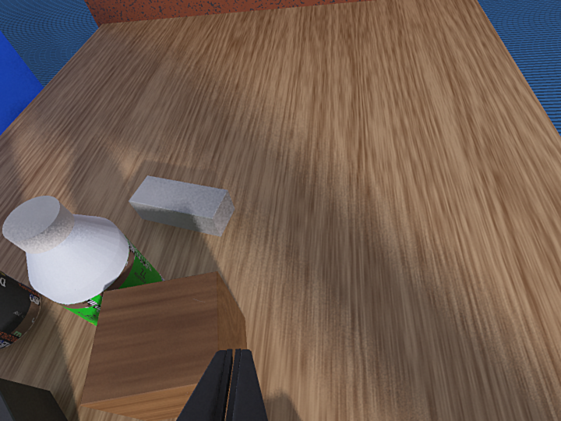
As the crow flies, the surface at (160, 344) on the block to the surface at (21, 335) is 17.6 centimetres.
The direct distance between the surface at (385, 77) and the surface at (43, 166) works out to 44.3 centimetres.
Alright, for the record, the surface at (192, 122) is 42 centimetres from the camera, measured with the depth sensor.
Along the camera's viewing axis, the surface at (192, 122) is 42 centimetres out.
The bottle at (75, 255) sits 18.6 centimetres from the camera.
